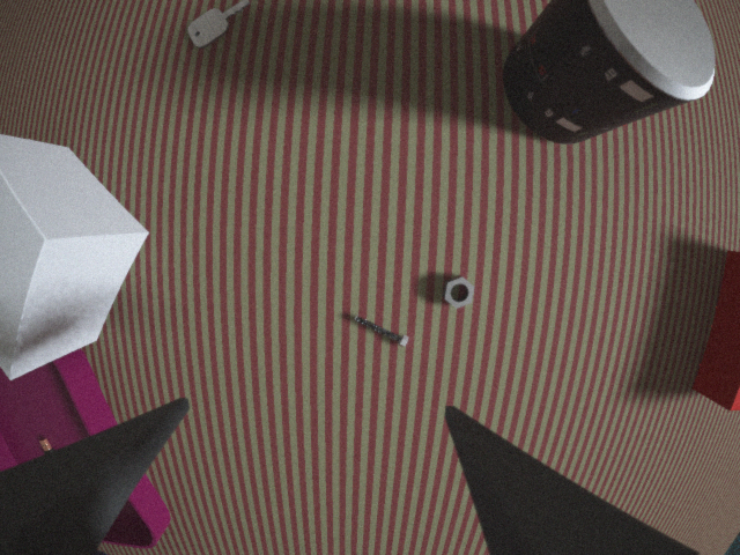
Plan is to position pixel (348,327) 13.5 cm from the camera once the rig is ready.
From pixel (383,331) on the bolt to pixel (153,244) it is 16 cm.
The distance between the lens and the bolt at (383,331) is 20.7 cm.
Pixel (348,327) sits 21.2 cm from the camera.
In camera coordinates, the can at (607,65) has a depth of 9.8 cm.
